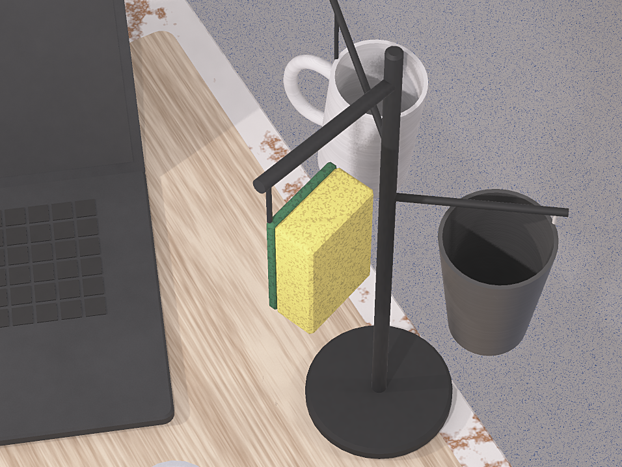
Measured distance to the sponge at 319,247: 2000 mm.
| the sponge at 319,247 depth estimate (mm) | 2000 |
